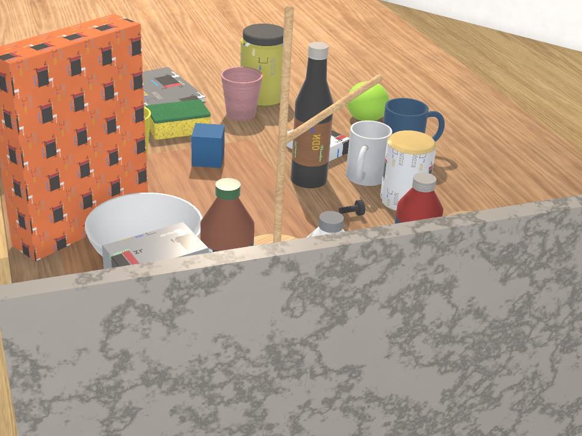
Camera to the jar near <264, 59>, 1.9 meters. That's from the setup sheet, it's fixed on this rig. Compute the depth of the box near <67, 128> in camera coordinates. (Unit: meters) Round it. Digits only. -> 1.35
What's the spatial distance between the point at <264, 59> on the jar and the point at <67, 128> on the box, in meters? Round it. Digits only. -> 0.66
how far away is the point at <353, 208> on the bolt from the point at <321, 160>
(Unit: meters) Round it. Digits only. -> 0.13
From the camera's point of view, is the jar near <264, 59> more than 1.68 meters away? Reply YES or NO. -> YES
